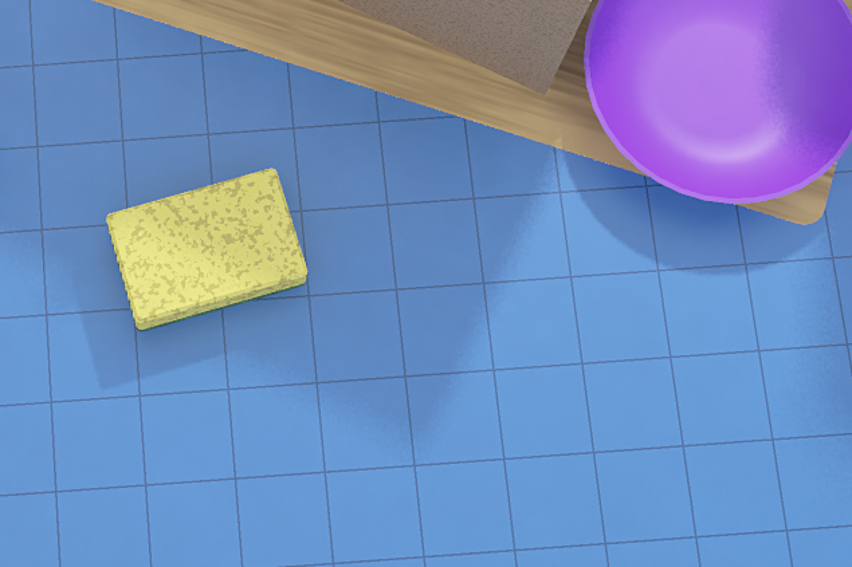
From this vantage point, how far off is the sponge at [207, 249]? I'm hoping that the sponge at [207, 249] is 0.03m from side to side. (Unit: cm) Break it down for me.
True size ≈ 7.1 cm
Endpoints: (190, 190), (224, 307)
Size in pixels = √((224 - 190)² + (307 - 190)²) = 122 px
Focal length ≈ 2210 px
Depth = focal length × true size / size in pixels = 2210 × 7.1 / 122 = 128.6 cm
